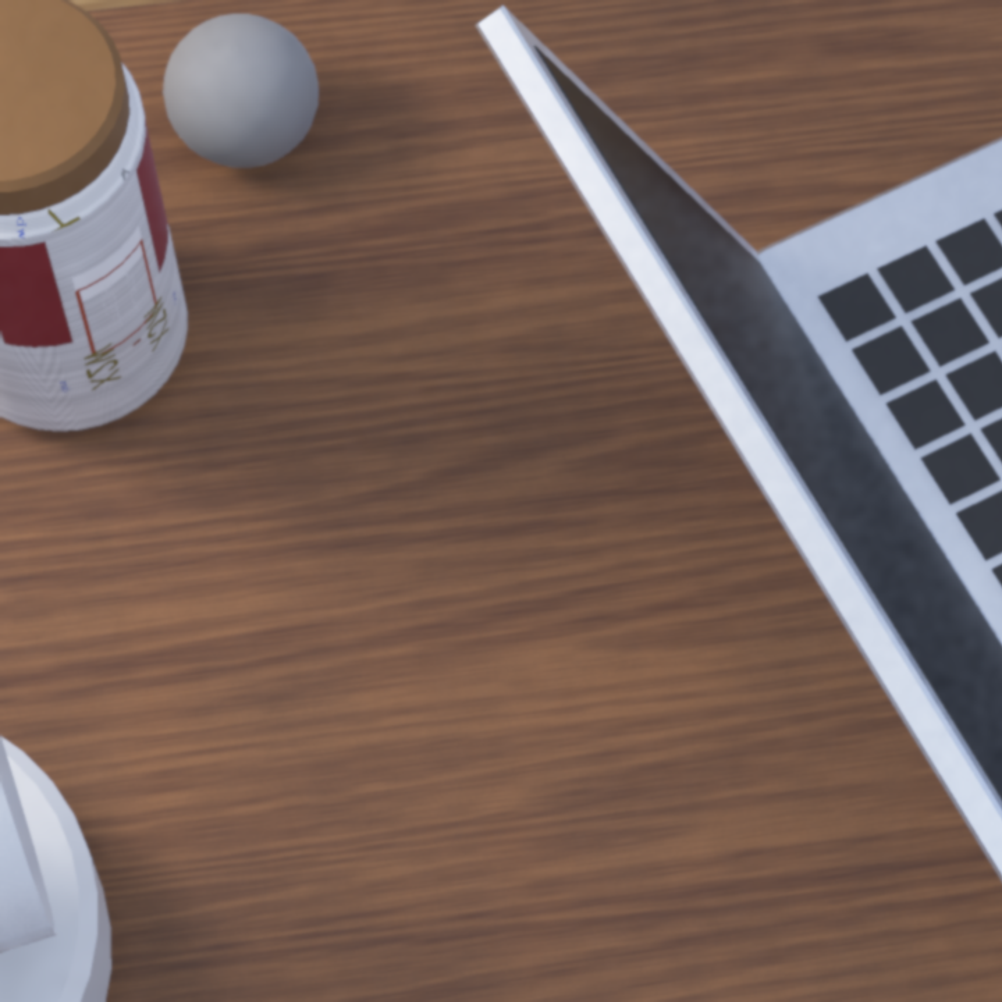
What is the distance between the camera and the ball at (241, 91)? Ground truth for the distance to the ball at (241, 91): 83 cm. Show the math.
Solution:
Depth = 83.0 cm (given)
No estimate is needed, so the answer is 83.0 cm.
